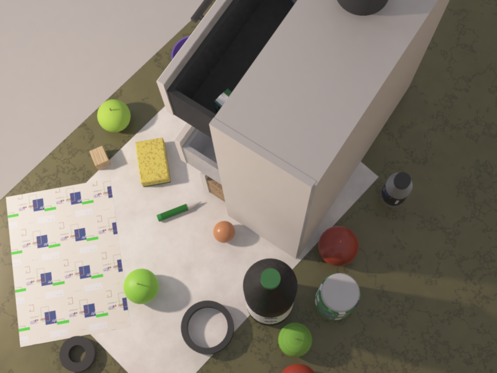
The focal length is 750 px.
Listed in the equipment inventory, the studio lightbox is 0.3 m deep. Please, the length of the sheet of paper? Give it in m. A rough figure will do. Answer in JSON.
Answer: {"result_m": 0.3}
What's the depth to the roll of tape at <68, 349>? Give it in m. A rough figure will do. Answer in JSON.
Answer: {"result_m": 1.4}
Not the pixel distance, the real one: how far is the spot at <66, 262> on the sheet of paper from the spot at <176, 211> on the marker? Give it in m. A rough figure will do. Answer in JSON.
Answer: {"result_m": 0.2}
